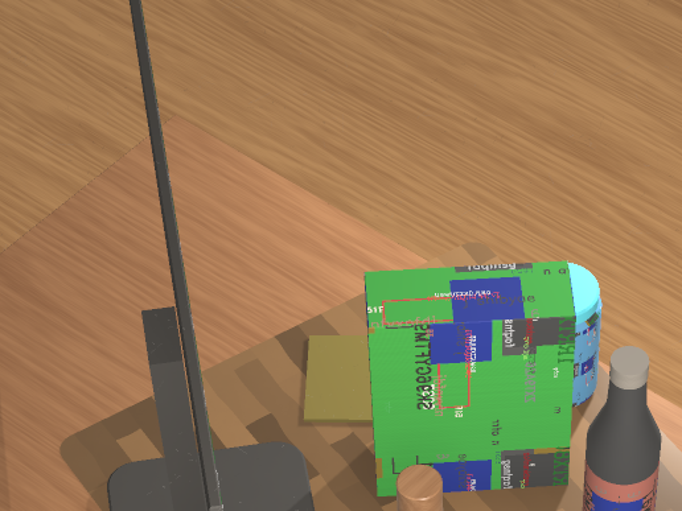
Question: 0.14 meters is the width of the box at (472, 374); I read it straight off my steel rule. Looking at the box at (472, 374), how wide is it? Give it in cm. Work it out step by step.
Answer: Actual size = 14.0 cm, as given
So the width is 14.0 cm.
